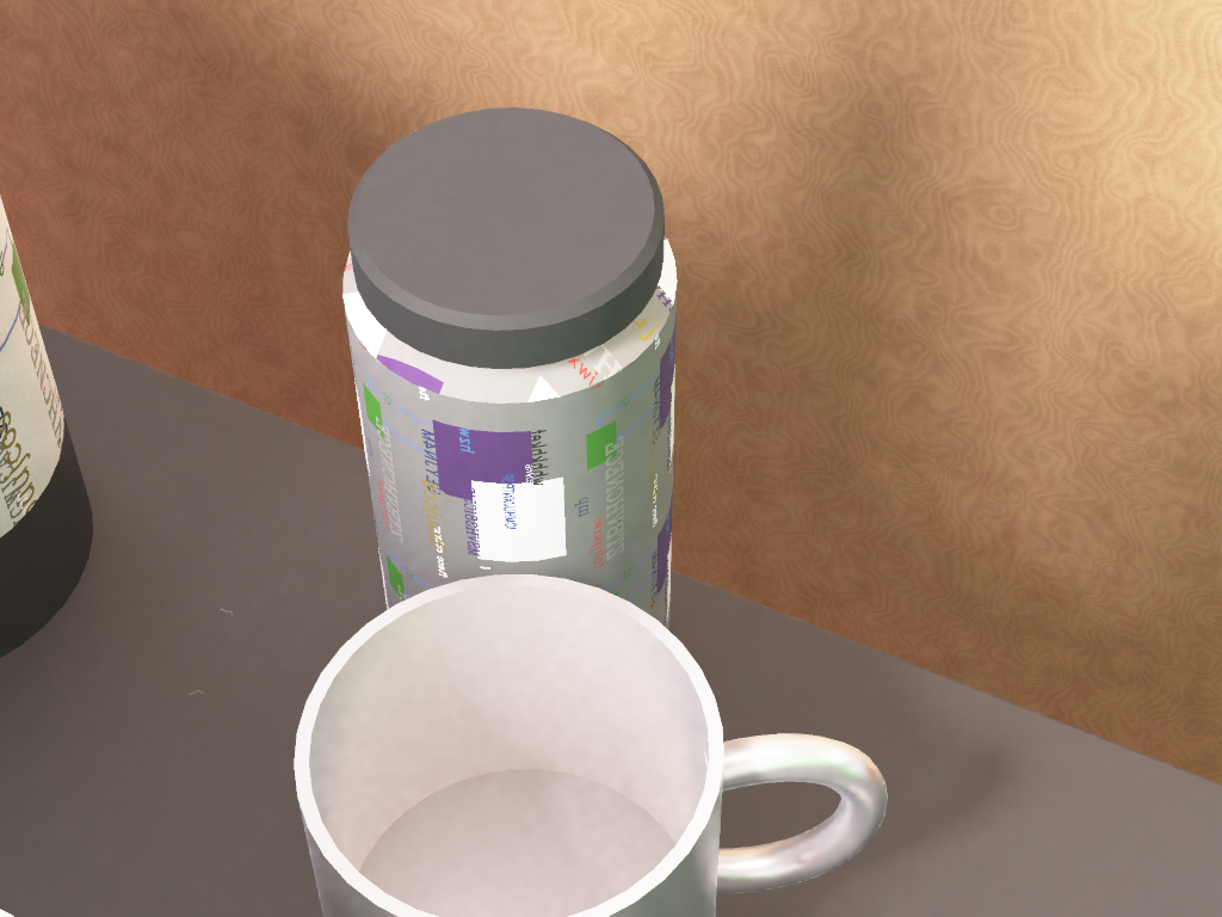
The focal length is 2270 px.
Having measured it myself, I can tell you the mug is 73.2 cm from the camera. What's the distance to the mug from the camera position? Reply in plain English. 73.2 cm, as you mentioned.
